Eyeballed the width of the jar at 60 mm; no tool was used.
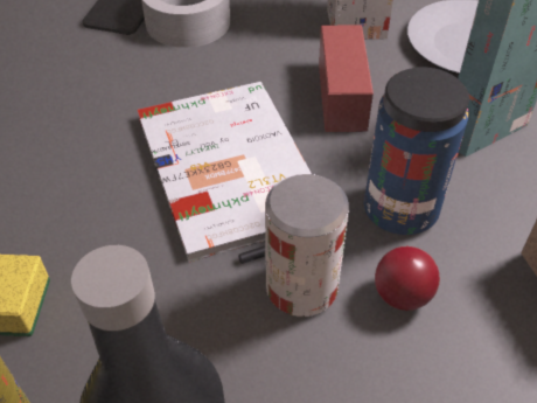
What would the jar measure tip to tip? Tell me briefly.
160 mm end to end.
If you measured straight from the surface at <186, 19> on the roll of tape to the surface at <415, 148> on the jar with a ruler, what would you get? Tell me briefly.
~391 mm
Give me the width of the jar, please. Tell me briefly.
Looks like 73 mm.
